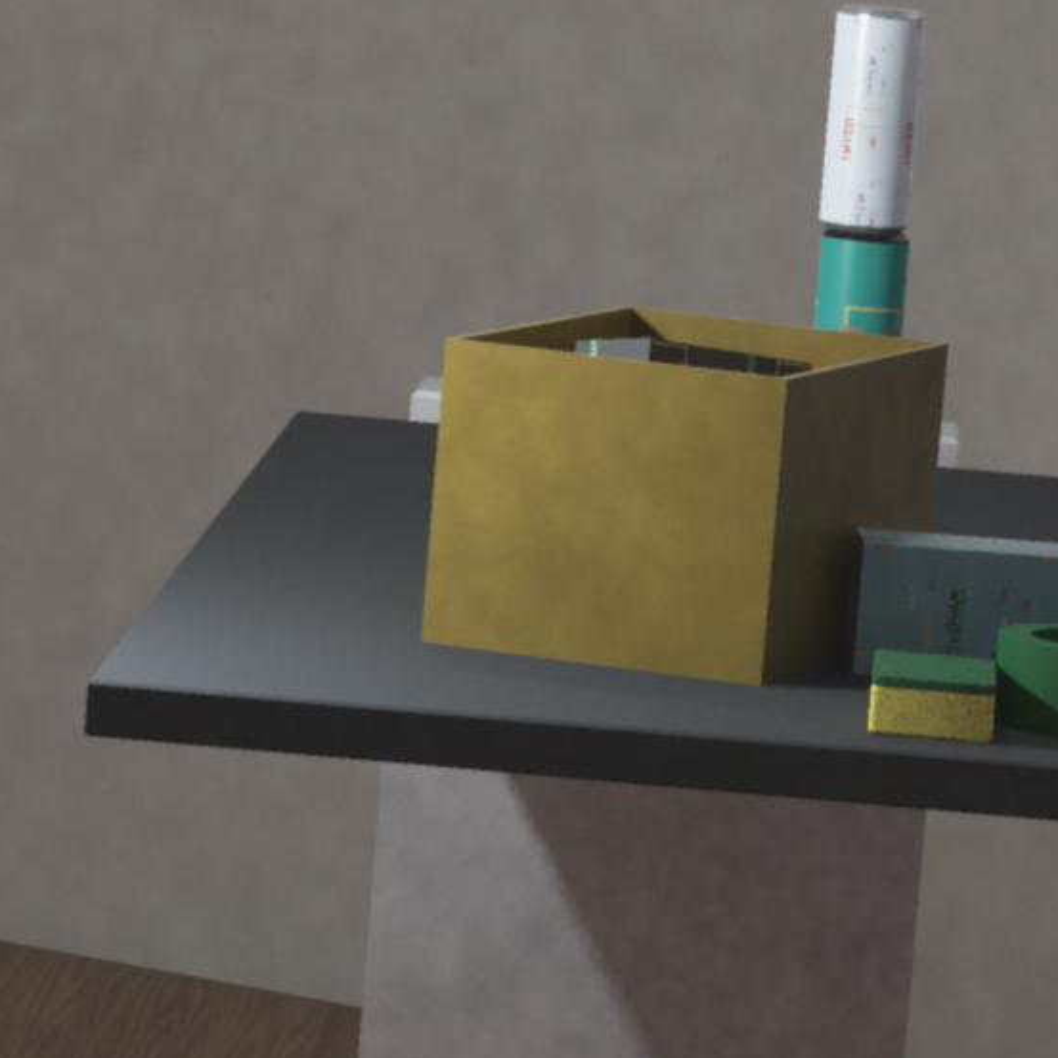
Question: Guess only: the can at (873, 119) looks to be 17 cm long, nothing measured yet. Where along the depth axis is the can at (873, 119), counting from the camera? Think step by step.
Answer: Physical size ≈ 13.6 cm
Endpoints: (862, 233), (882, 6)
Size in pixels = √((882 − 862)² + (233 − 6)²) = 228 px
Focal length ≈ 7880 px
Depth = focal length × physical size ÷ size in pixels = 7880 × 13.6 ÷ 228 = 470.0 cm
